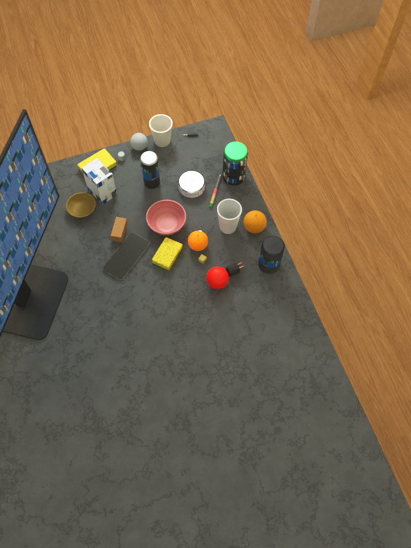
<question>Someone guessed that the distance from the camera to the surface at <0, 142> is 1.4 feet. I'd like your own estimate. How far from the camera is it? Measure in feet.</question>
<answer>9.2</answer>
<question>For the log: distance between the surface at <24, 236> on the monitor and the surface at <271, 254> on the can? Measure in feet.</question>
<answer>2.2</answer>
